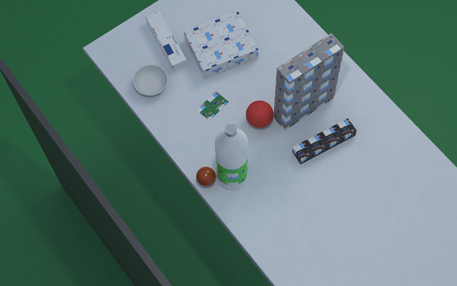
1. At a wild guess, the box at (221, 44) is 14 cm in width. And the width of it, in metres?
0.19
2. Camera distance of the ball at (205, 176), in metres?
2.3
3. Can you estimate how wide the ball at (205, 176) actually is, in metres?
0.06
